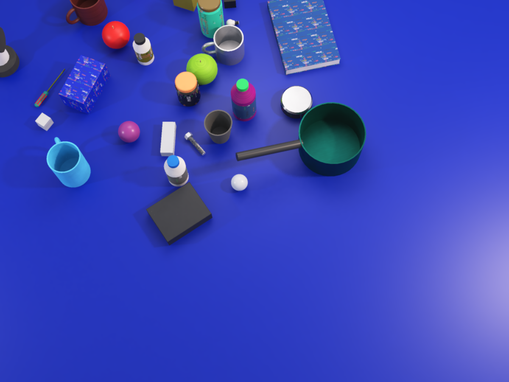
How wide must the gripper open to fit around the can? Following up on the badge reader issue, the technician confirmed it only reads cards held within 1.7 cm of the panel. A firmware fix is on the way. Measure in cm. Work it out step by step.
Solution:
Depth ≈ 192.7 cm
Endpoints: (281, 102), (312, 102)
Size in the image = 312 - 281 = 31 px
Focal length ≈ 730 px
Physical size = depth · size in the image / focal length = 192.7 · 31 / 730 = 8.2 cm
